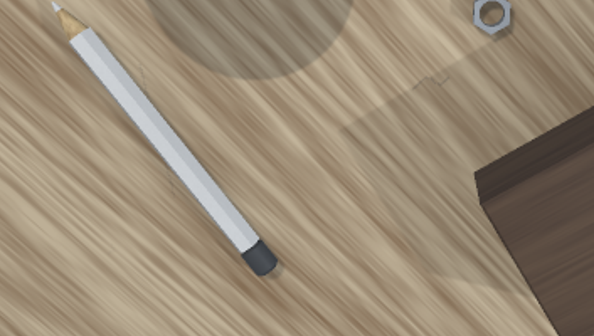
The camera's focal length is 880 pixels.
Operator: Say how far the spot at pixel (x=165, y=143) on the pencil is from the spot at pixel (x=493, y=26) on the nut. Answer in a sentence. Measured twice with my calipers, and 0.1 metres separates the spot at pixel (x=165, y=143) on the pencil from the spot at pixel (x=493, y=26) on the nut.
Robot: Measured point to point, the spot at pixel (x=165, y=143) on the pencil and the spot at pixel (x=493, y=26) on the nut are 0.1 metres apart.
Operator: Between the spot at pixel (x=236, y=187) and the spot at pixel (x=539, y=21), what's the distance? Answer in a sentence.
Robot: The direct distance between the spot at pixel (x=236, y=187) and the spot at pixel (x=539, y=21) works out to 0.1 metres.
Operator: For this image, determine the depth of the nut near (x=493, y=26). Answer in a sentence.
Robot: Measured from the camera, the nut near (x=493, y=26) is 0.24 metres away.
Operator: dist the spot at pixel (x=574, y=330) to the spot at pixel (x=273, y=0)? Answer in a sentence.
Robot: From the spot at pixel (x=574, y=330) to the spot at pixel (x=273, y=0) it is 0.13 metres.
